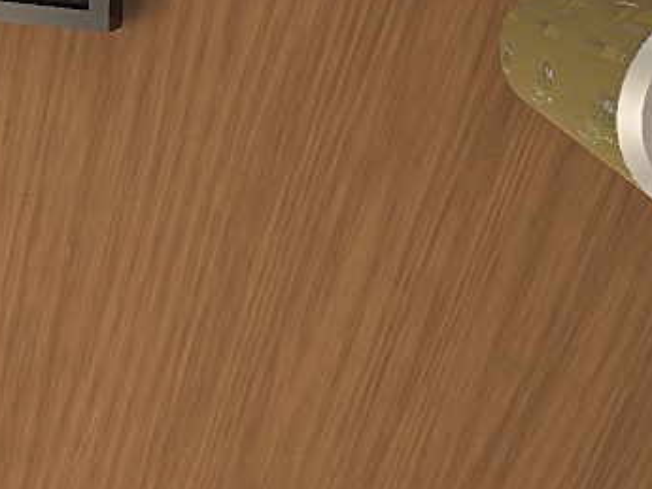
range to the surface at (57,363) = 13.8 in.
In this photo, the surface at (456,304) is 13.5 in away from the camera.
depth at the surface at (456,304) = 13.5 in.
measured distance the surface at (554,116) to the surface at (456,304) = 4.6 in.
